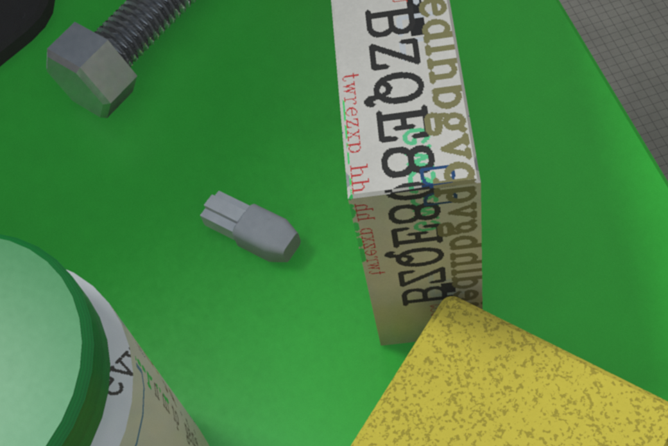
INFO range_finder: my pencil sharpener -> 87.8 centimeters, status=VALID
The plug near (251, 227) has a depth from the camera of 34.1 centimeters.
